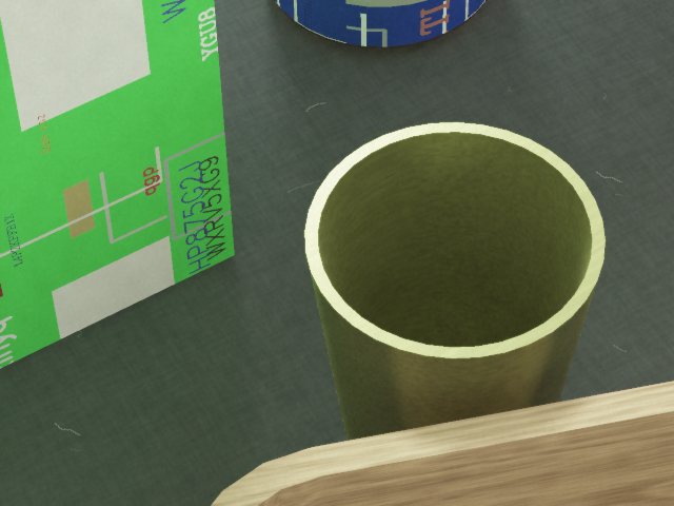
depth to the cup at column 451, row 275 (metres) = 0.589
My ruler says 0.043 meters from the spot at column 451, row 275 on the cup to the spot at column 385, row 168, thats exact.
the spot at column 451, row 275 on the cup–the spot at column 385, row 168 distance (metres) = 0.043
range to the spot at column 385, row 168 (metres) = 0.521
